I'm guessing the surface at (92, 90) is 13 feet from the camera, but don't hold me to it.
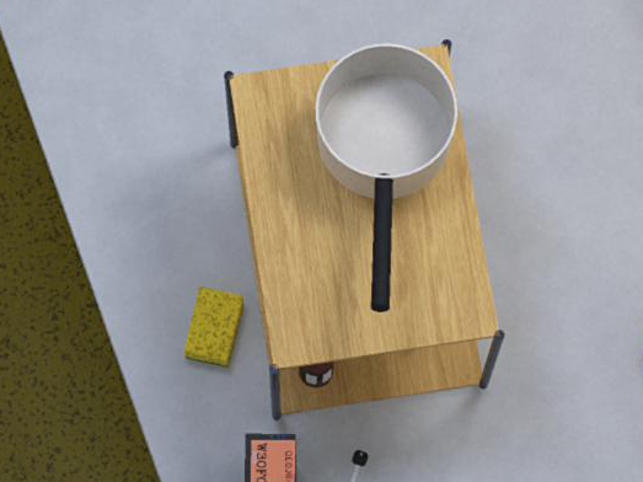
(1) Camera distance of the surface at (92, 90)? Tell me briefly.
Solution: Approximately 10.9 feet.
